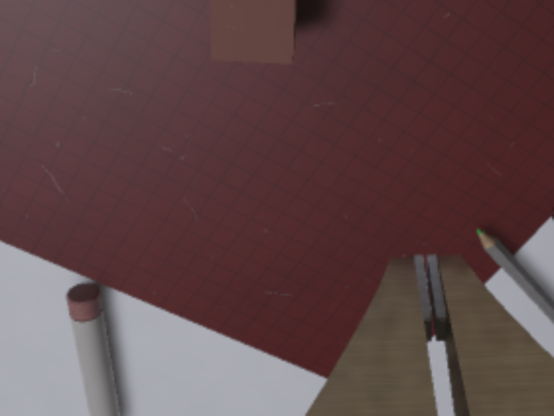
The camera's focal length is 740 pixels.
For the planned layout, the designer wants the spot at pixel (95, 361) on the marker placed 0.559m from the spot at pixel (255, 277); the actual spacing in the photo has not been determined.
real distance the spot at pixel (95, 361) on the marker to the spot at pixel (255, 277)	0.111m.
